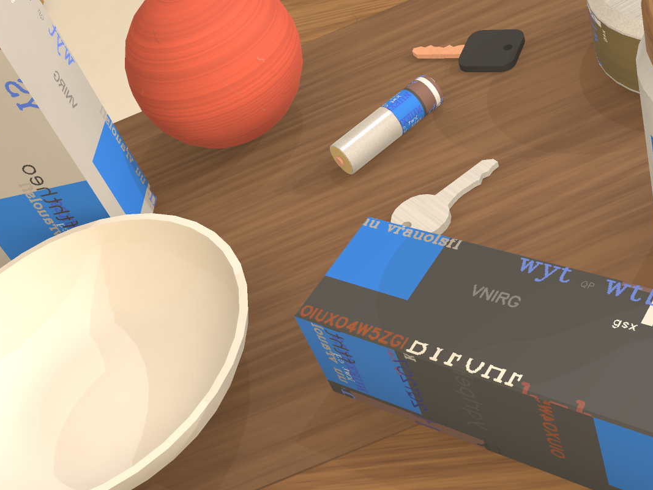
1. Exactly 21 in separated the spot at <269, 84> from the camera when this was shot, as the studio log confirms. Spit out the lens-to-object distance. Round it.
21 in.
